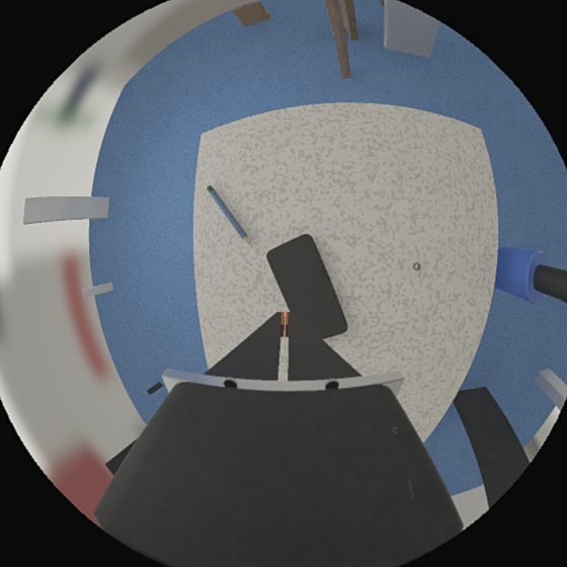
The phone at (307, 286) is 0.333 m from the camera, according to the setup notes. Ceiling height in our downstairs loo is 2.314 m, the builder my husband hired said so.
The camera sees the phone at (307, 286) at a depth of 0.333 m.
